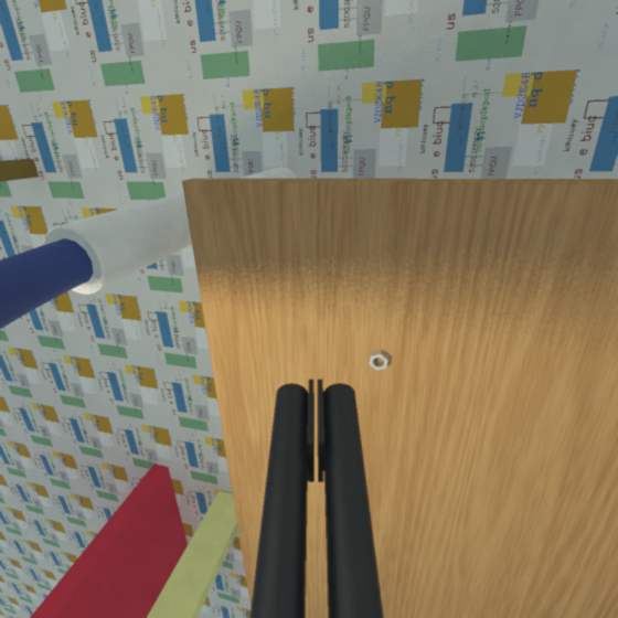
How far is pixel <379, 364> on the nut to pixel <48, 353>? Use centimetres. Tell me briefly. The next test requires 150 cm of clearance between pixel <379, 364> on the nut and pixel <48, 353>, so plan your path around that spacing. 194.7 cm or so.
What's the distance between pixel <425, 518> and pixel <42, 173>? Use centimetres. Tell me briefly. Just about 165.2 cm.
